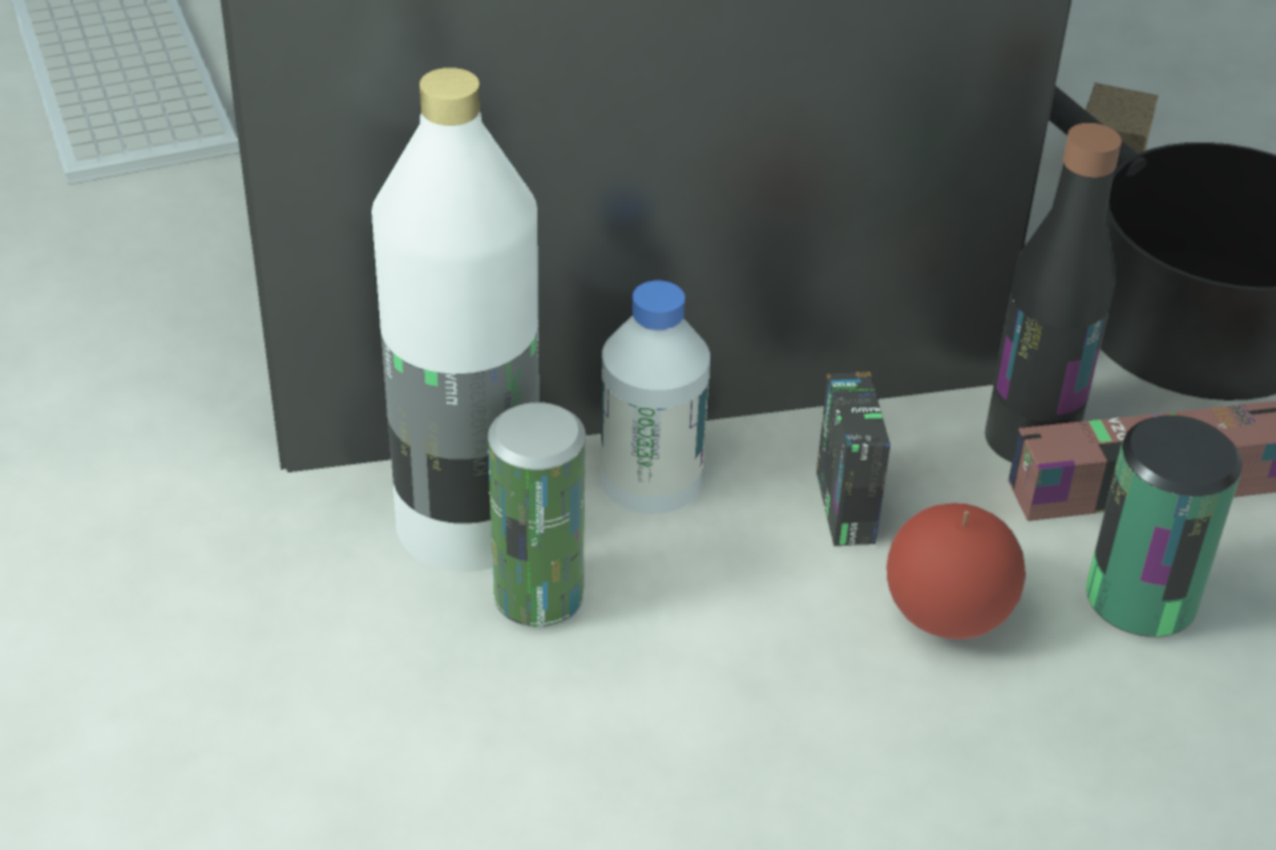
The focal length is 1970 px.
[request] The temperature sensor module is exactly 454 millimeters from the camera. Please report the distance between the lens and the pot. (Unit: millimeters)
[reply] 1422 millimeters
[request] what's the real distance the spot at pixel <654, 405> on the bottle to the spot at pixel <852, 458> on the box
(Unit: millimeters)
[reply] 120 millimeters
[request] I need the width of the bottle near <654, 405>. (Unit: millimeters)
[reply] 62 millimeters
